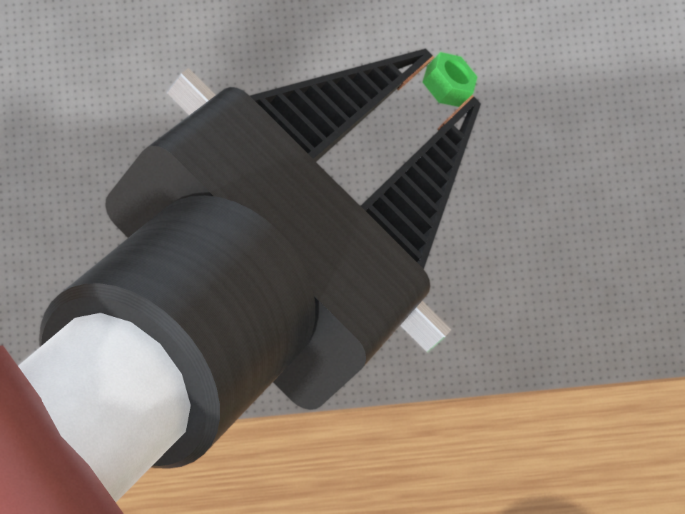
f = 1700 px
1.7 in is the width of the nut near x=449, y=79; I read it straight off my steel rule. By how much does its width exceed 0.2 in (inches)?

It works out to 1.5 in.

